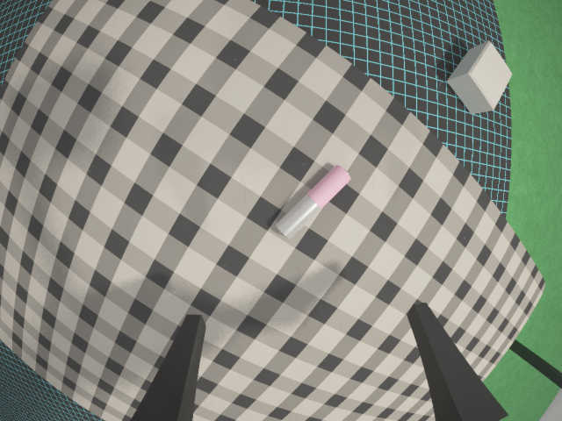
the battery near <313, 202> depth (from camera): 13 cm
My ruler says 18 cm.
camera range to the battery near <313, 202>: 18 cm
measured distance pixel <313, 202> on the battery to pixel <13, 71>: 31.6 cm
